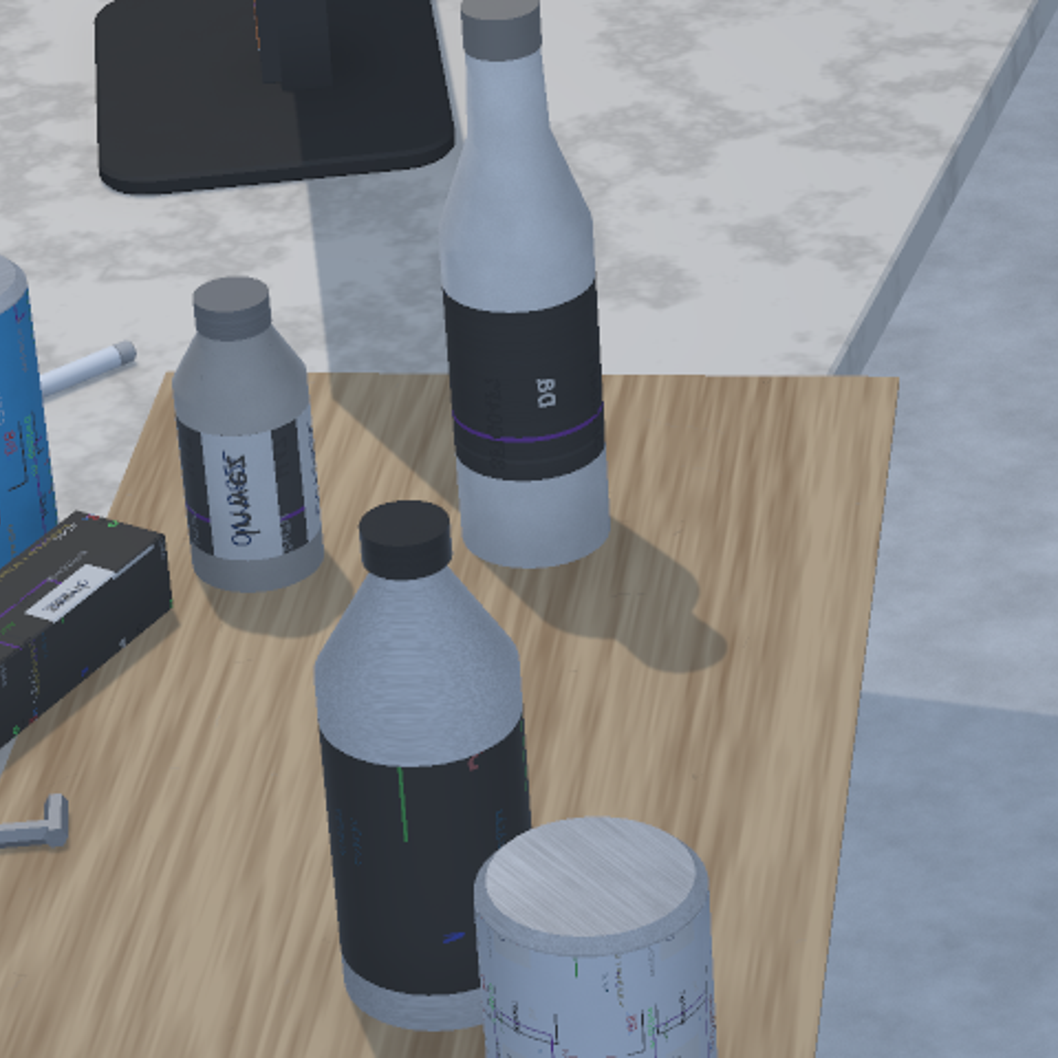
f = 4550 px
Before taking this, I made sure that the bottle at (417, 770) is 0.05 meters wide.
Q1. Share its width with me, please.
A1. 0.05 meters

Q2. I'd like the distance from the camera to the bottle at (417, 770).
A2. That's 1.12 meters.

